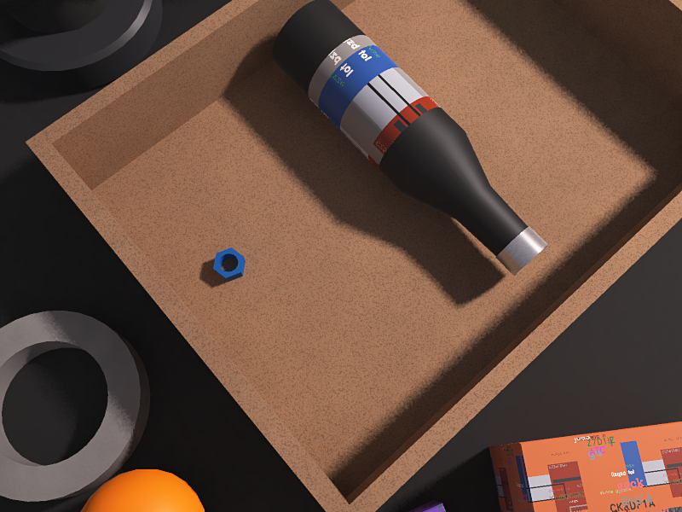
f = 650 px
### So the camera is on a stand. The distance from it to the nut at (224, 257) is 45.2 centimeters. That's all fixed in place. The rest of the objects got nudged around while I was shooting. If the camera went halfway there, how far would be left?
22.6 centimeters

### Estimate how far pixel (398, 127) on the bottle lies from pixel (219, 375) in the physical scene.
19.5 centimeters

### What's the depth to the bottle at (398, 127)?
42.7 centimeters

